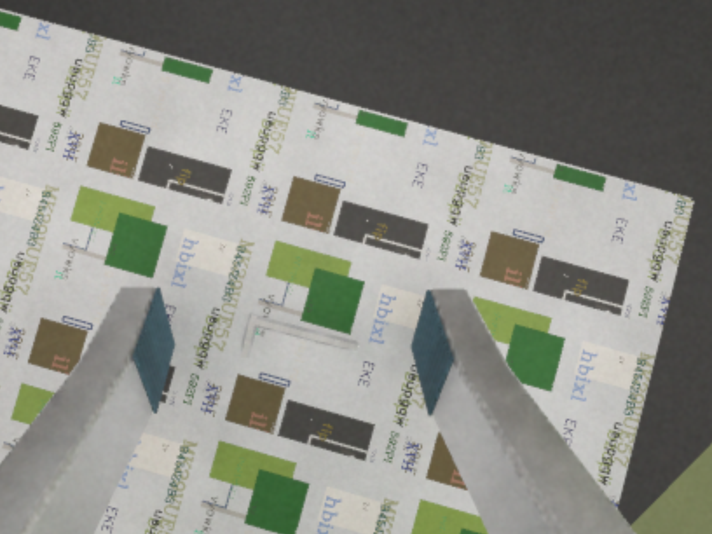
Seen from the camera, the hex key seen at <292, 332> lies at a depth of 123 mm.
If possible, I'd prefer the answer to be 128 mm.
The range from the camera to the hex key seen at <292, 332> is 123 mm.
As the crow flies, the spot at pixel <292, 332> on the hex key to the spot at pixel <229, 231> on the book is 35 mm.
